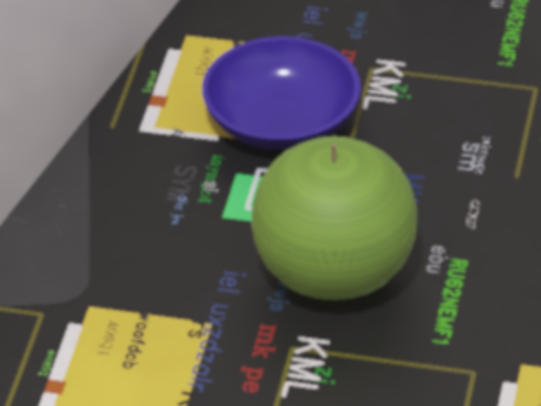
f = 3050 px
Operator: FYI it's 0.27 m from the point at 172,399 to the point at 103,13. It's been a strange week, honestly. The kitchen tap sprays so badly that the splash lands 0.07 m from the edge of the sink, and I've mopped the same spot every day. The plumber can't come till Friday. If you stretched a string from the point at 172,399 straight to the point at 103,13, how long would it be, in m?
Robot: 0.27
